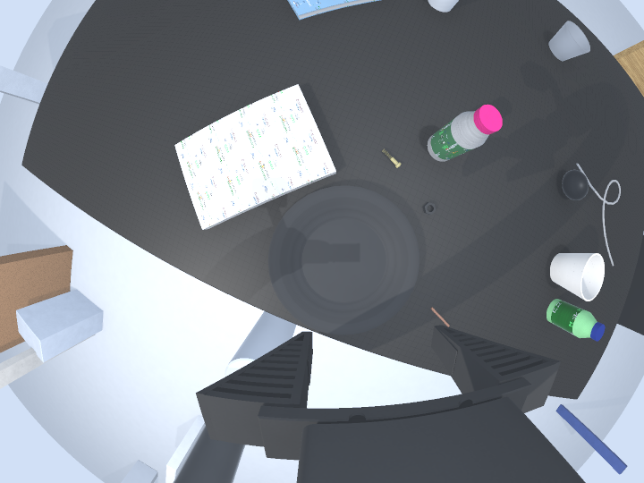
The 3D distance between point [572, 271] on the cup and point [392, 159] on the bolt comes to 0.359 m.
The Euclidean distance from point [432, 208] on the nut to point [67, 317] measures 1.847 m.
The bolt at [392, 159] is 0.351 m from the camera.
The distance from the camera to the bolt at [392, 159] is 0.351 m.
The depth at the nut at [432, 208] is 0.359 m.
